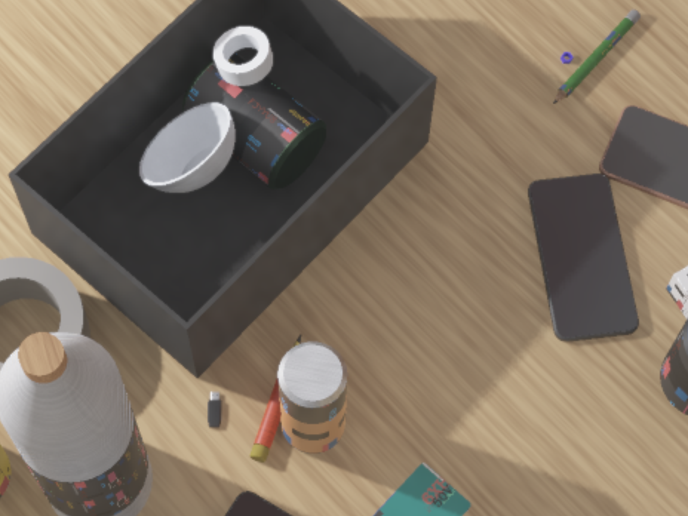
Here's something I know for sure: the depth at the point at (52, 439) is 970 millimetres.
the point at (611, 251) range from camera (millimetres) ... 1242
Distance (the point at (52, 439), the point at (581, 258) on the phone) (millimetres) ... 452
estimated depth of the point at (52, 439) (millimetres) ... 970
